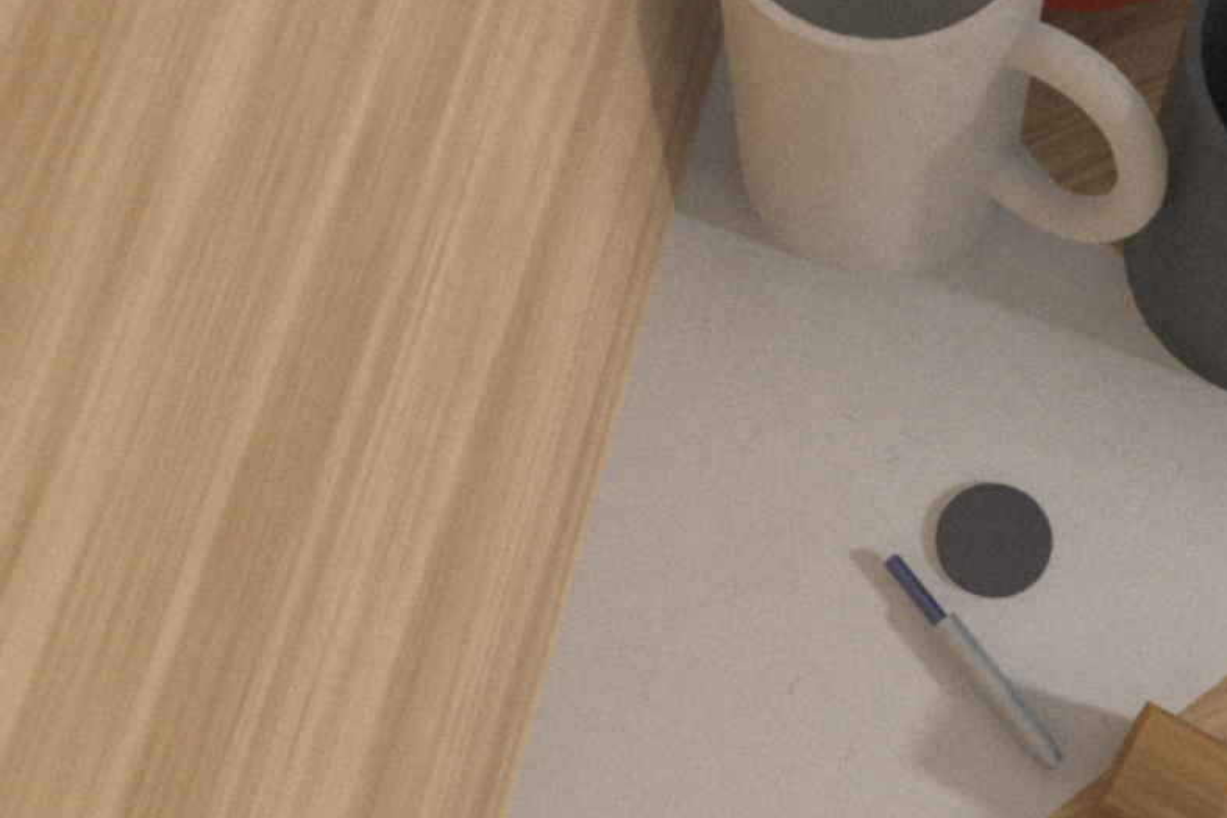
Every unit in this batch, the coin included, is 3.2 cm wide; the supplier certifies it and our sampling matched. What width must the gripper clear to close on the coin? 3.2 cm.
